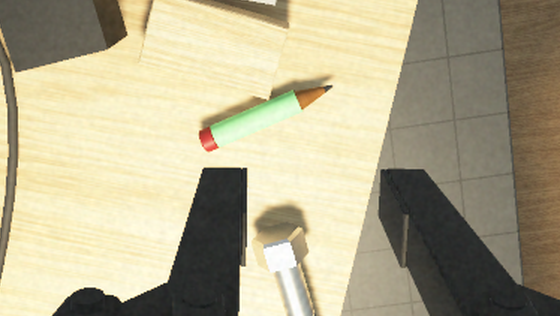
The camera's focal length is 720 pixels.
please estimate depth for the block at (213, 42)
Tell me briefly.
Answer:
433 millimetres from the camera.
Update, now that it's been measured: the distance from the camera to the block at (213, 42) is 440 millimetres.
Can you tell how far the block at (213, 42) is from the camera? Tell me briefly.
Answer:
Depth: 440 millimetres.
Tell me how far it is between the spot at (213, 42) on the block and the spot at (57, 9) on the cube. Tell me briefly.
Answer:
It comes to 95 millimetres.
